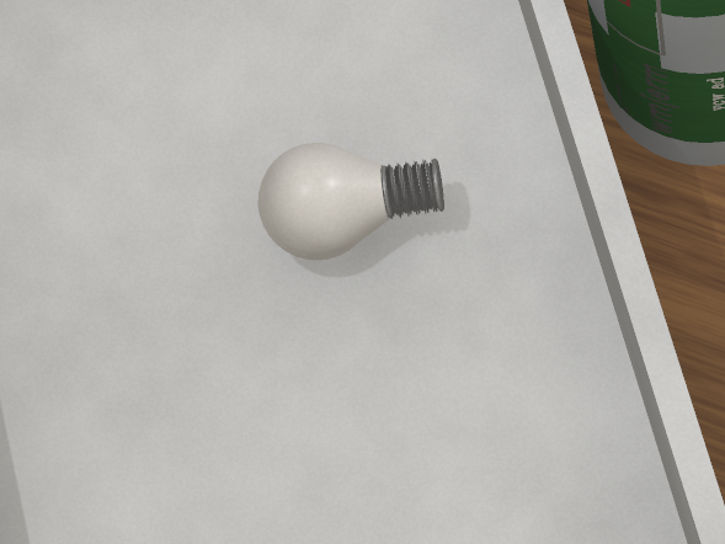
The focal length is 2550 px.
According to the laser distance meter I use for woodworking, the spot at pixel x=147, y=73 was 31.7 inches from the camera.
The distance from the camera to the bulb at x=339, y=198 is 29.3 inches.
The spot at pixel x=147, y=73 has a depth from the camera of 31.7 inches.
